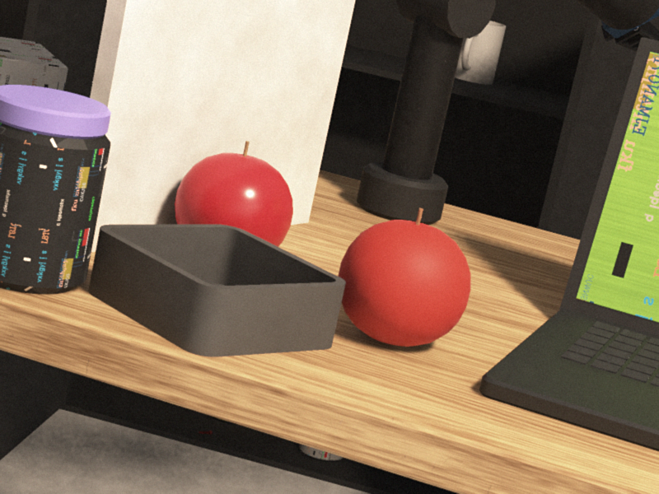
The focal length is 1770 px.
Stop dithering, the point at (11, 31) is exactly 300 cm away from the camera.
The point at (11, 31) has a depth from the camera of 300 cm.
